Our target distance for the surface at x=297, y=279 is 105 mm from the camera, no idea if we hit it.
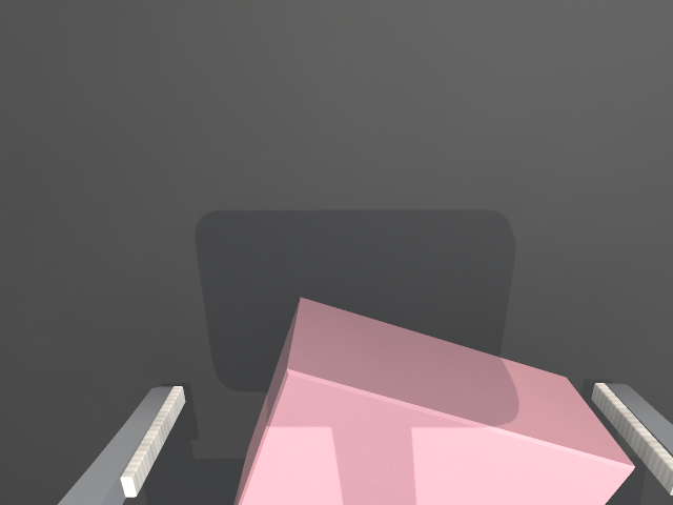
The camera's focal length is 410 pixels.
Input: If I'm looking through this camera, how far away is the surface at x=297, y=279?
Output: 97 mm
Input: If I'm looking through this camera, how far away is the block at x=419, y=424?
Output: 77 mm
